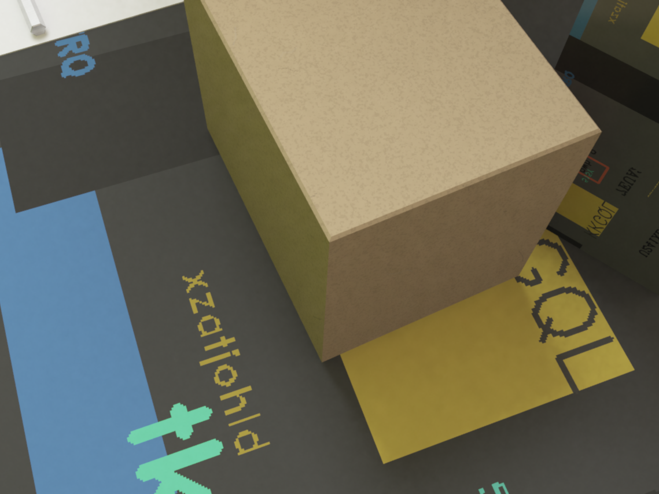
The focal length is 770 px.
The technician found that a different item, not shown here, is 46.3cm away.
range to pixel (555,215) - 26.2cm.
